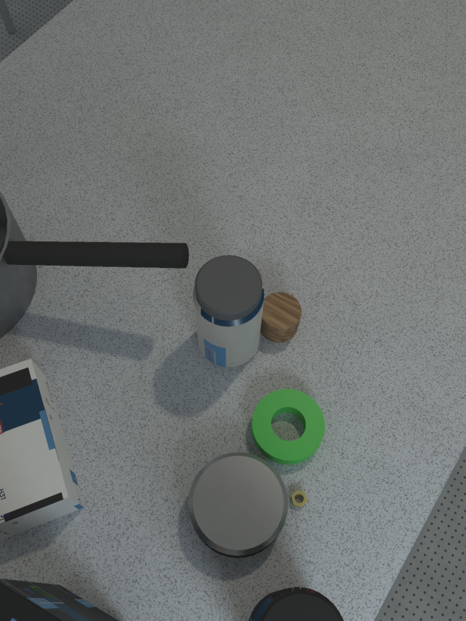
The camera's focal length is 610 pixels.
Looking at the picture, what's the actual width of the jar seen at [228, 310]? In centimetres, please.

5.7 centimeters.

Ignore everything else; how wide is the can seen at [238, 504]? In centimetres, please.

8.4 centimeters.

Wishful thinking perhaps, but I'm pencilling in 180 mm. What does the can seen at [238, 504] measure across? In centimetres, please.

8.4 centimeters.

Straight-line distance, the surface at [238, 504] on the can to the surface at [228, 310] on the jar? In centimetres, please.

16.6 centimeters.

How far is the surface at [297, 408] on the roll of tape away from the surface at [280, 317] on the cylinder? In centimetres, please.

8.9 centimeters.

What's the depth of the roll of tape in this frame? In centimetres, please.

56.9 centimeters.

